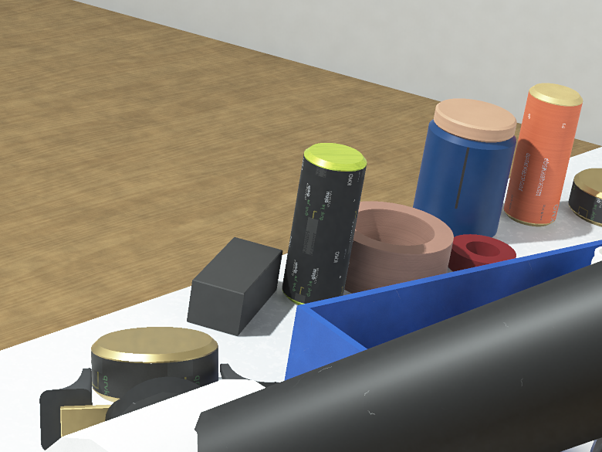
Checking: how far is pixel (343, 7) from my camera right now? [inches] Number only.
190
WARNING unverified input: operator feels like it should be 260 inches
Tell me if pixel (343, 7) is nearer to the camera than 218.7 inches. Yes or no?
Yes.
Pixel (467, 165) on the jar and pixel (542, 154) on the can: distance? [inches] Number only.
4.2
